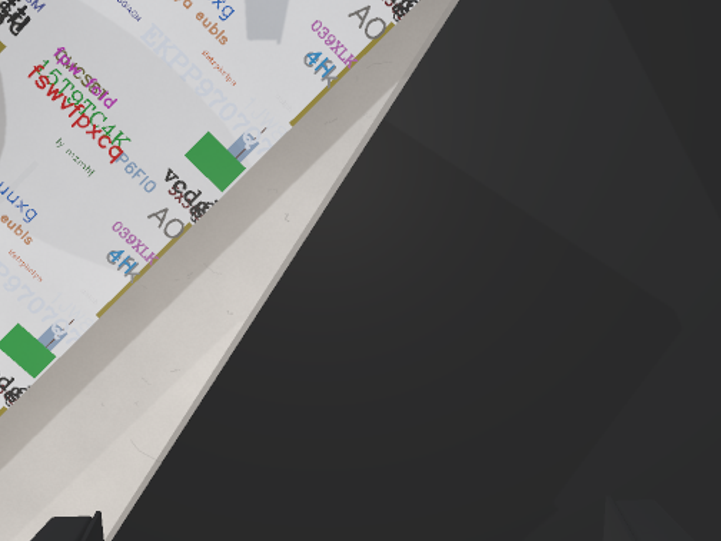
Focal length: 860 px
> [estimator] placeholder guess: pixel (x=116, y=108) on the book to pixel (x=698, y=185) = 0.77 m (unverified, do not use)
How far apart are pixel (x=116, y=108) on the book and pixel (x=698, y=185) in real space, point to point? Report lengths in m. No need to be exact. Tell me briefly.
Close to 0.95 m.
